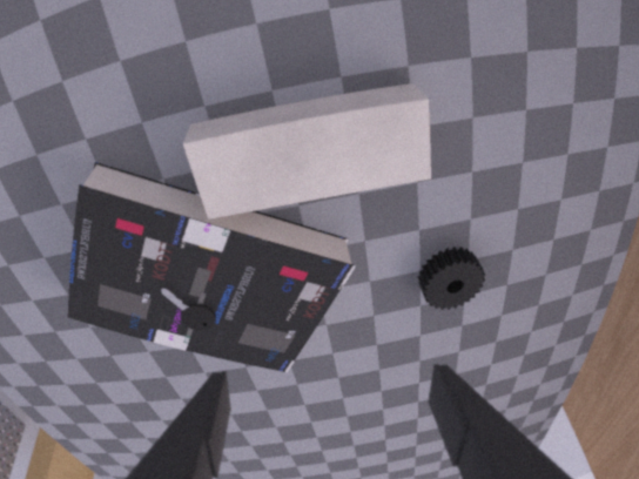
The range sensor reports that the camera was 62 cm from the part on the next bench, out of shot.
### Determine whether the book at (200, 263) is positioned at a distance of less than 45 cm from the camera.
yes

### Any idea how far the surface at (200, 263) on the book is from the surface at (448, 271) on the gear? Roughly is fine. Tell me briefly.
19 cm

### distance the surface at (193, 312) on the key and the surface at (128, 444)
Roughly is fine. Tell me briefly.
It comes to 34 cm.

